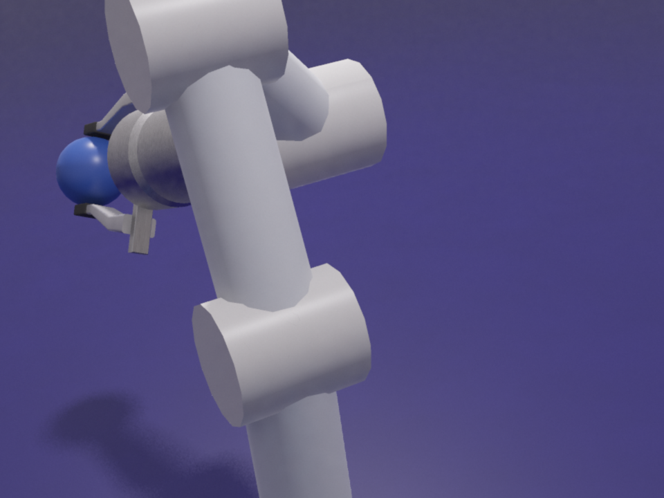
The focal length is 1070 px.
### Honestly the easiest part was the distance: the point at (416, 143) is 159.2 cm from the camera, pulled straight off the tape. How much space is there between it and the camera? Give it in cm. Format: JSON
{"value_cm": 159.2}

